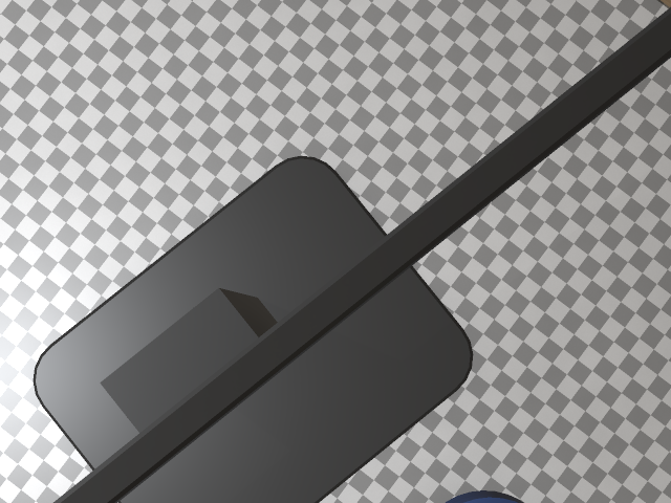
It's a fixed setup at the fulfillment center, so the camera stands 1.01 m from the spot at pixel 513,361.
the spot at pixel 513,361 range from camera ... 1.01 m
